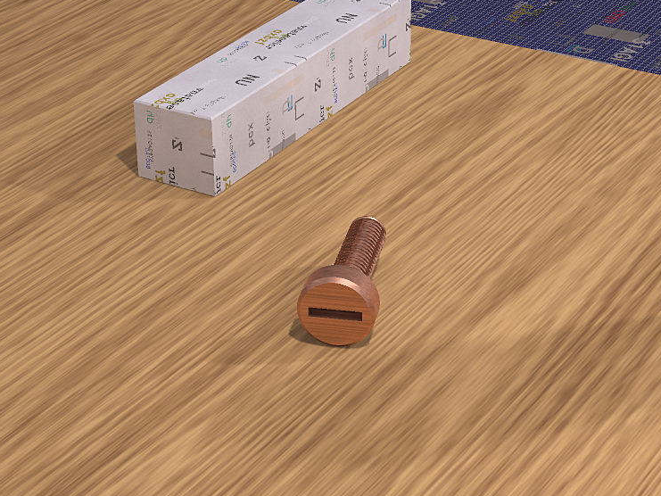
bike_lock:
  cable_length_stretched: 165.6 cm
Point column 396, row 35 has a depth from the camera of 91 cm.
